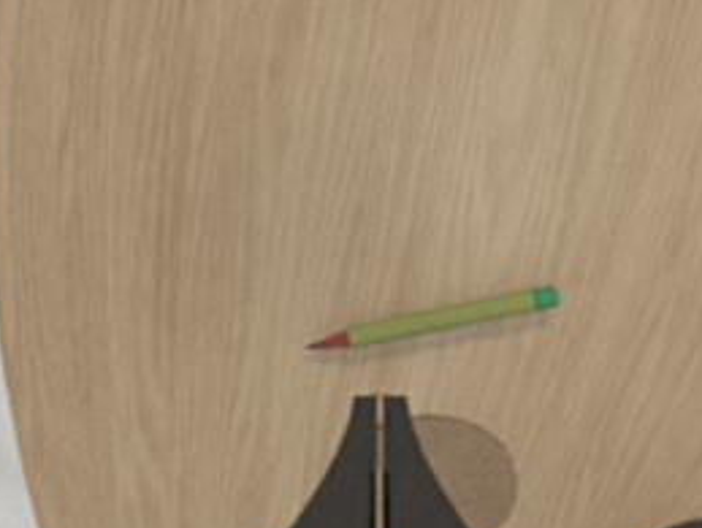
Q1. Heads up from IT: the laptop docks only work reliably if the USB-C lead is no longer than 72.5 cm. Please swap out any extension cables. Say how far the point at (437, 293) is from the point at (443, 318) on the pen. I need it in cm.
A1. 1.1 centimeters.

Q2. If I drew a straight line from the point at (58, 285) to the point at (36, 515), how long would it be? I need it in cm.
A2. 15.2 centimeters.

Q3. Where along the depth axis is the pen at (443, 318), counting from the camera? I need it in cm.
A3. 22.2 centimeters.

